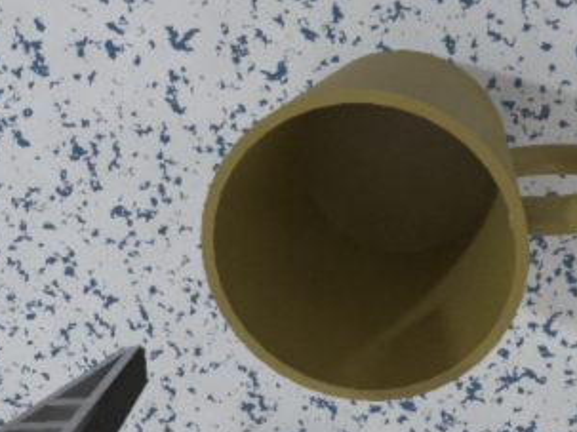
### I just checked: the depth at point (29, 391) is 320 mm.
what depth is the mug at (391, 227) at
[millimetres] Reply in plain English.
The camera is 253 mm from the mug at (391, 227).

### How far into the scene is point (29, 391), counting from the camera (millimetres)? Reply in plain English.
Using the given value, 320 mm.

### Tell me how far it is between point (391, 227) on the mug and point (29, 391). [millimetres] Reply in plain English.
Straight line: 172 mm.

